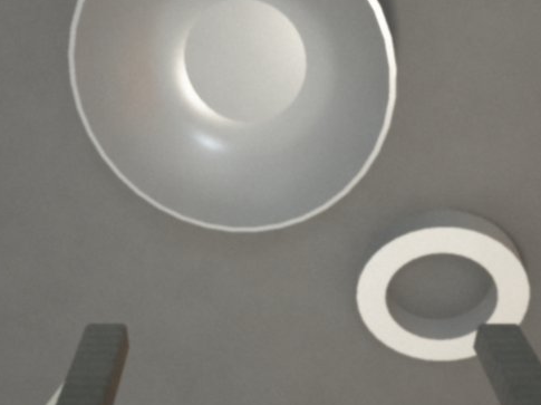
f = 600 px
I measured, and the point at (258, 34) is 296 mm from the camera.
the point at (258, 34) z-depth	296 mm
